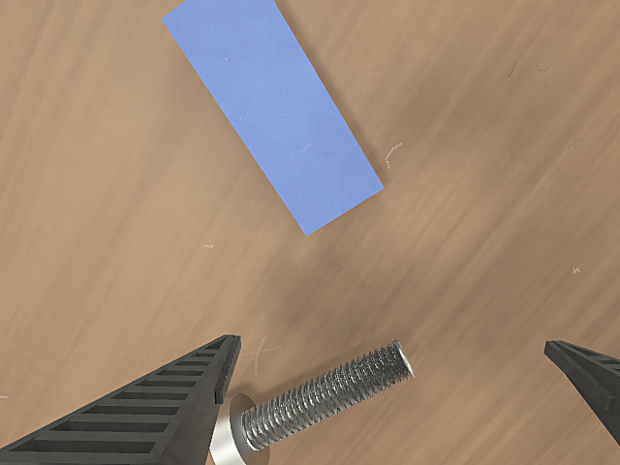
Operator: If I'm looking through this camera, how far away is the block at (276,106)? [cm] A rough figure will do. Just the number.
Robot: 12
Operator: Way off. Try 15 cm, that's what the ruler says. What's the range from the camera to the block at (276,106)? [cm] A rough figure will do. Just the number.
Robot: 15
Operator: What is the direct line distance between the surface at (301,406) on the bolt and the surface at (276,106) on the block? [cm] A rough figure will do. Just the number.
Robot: 14
